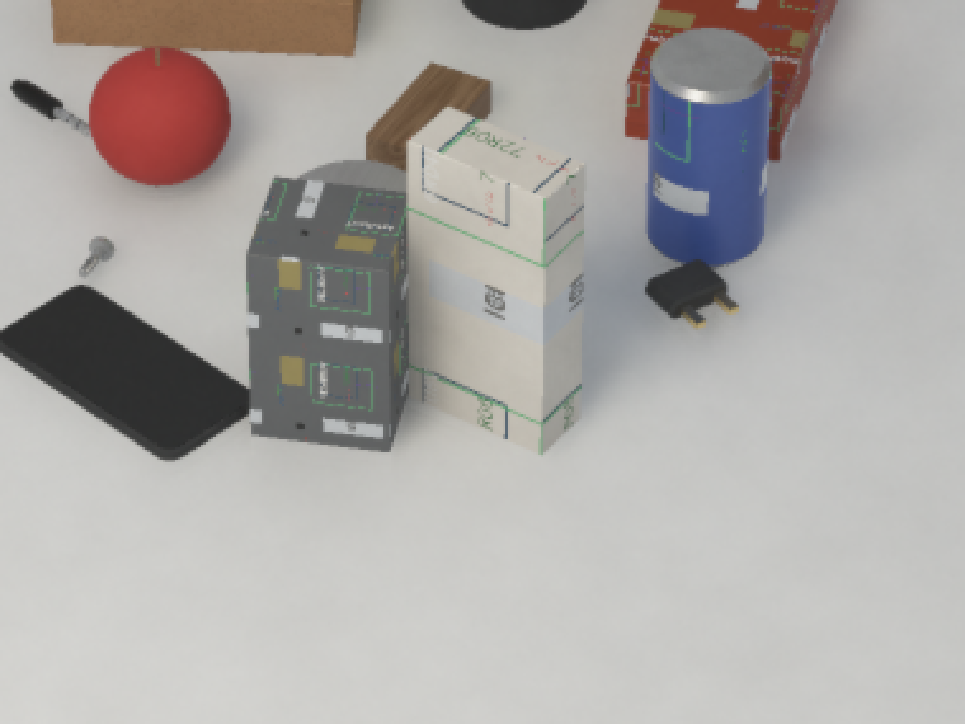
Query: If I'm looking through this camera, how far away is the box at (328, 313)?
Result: 2.89 m
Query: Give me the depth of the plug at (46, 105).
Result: 3.15 m
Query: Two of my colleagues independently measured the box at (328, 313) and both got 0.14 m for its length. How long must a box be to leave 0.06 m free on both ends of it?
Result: 0.26 m
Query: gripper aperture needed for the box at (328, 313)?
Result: 0.08 m
